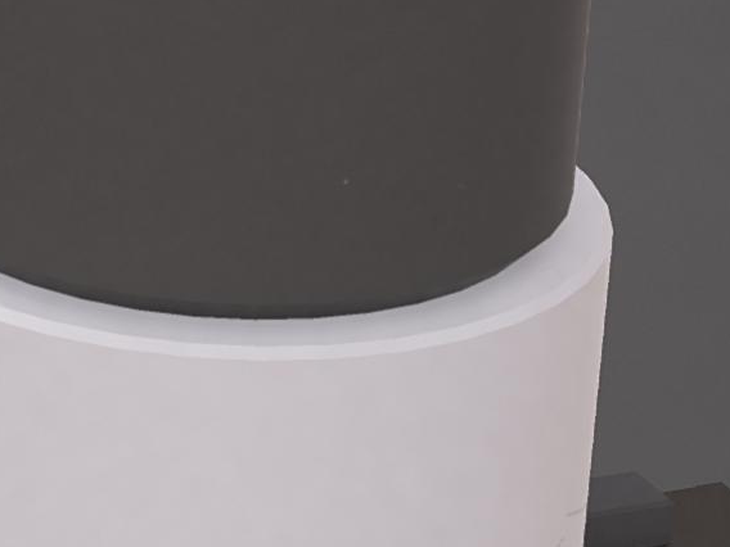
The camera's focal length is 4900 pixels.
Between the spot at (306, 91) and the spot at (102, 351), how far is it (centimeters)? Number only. 3.3
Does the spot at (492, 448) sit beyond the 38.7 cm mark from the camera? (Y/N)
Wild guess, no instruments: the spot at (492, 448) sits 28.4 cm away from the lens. Y
